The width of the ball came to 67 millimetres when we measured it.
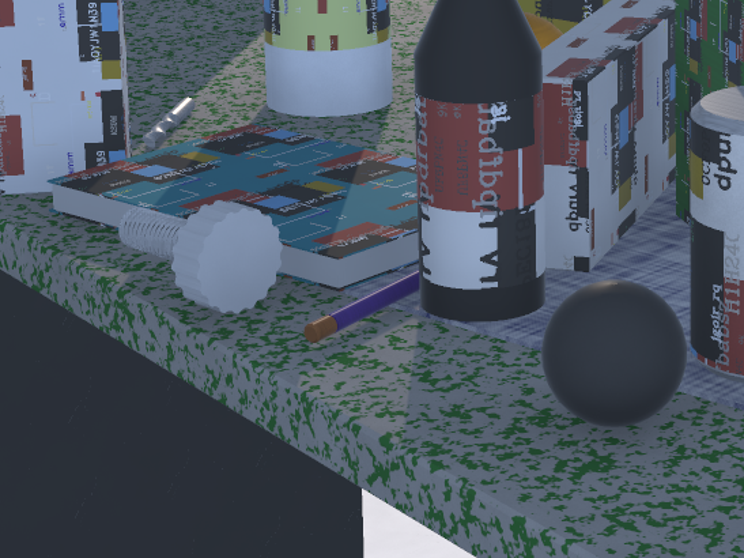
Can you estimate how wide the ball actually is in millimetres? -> 67 millimetres
